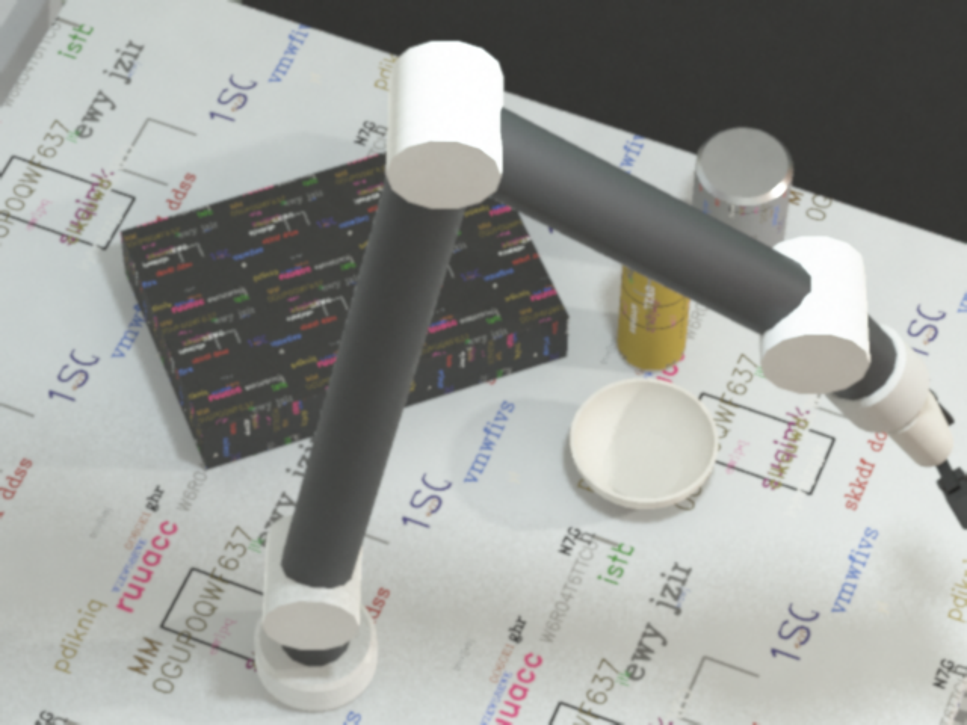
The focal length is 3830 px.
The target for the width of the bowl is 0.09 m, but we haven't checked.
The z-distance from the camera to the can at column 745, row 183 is 2.89 m.
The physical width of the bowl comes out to 0.11 m.
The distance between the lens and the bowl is 2.88 m.
